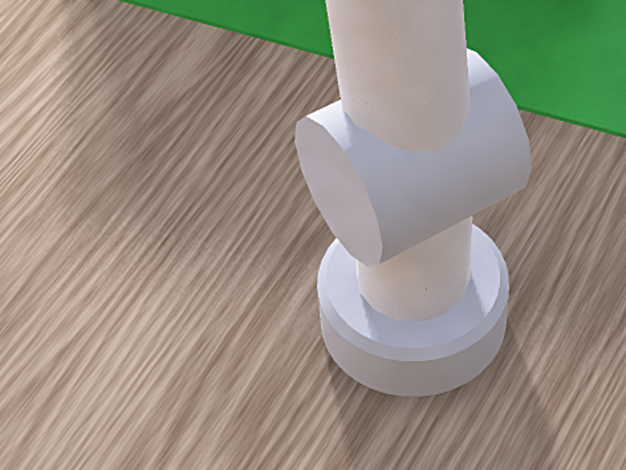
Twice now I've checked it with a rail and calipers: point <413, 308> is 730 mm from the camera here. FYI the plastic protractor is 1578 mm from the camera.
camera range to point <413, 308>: 730 mm
